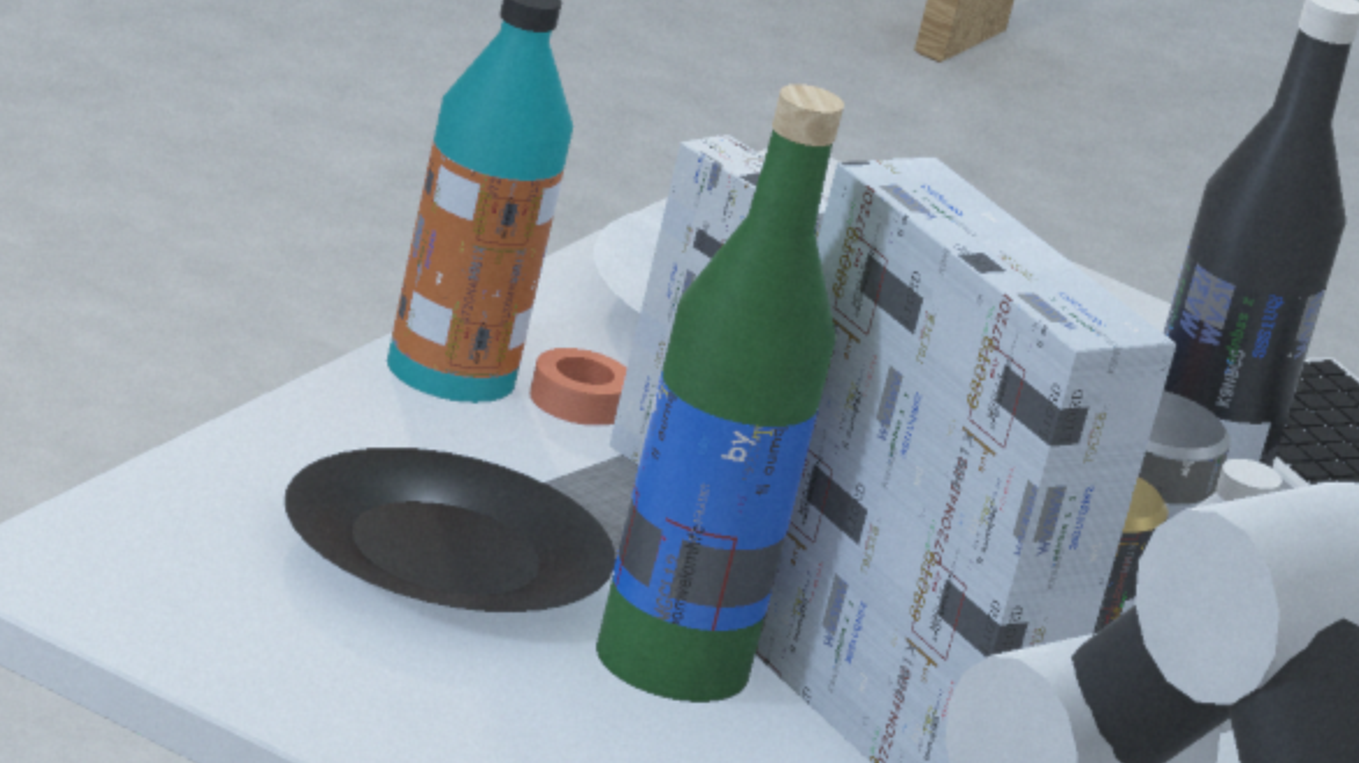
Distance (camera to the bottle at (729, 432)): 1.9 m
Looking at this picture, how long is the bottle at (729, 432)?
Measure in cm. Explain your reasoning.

Distance = 190.0 cm (given)
Endpoints: (662, 697), (815, 87)
Apparent size = √((815 − 662)² + (697 − 87)²) = 629 px
Focal length ≈ 5180 px
True size = distance × apparent size / focal length = 190.0 × 629 / 5180 = 23.1 cm
